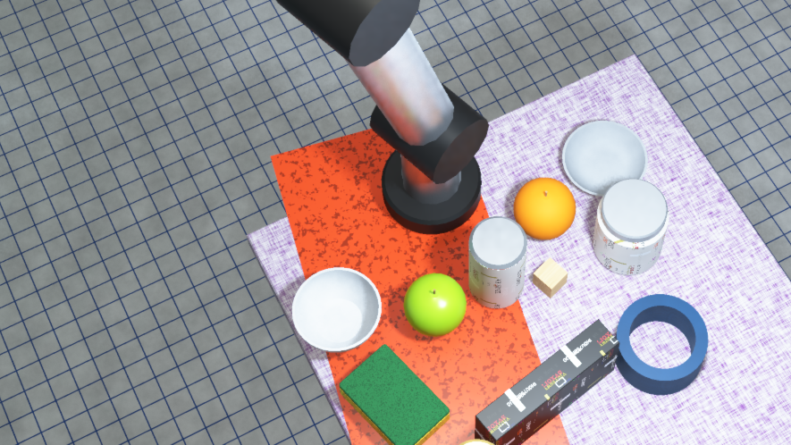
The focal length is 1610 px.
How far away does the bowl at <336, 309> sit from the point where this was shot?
About 1.89 m
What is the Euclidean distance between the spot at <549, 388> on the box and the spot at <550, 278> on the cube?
About 0.17 m
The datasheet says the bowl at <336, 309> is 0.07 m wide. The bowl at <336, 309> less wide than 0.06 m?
No
